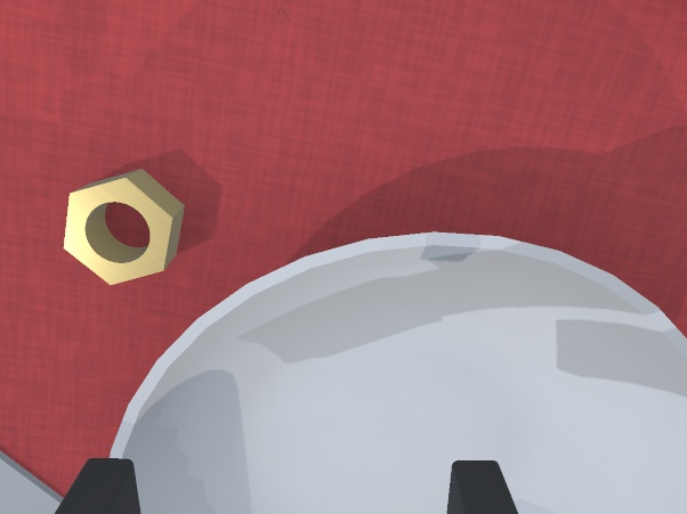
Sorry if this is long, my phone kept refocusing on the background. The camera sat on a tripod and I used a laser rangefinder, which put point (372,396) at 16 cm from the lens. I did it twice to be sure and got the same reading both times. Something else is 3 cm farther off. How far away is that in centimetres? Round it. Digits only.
19

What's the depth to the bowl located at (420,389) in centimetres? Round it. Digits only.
16

